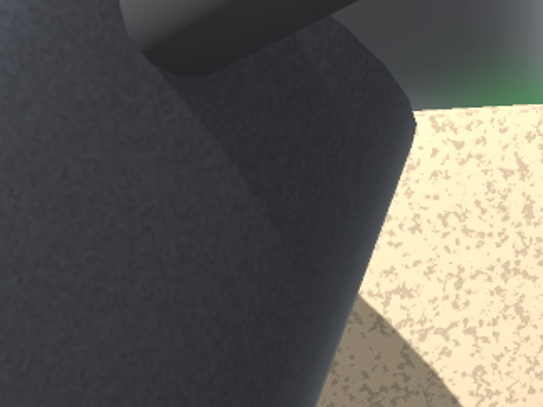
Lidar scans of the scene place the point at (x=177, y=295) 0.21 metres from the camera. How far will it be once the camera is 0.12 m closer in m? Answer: 0.09 m
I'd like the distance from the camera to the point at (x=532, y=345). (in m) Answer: 0.412 m
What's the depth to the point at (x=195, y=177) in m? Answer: 0.21 m
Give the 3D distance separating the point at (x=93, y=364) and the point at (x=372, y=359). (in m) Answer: 0.219 m
